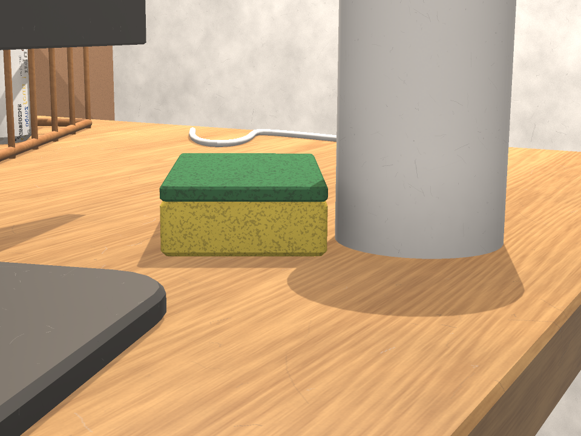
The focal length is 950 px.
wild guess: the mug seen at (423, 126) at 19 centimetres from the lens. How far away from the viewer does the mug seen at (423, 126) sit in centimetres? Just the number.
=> 36.1
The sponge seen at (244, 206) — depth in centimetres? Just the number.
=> 36.7
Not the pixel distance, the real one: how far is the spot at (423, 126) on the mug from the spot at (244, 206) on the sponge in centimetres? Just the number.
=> 7.5
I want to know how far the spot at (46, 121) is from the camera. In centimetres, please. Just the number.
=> 83.5
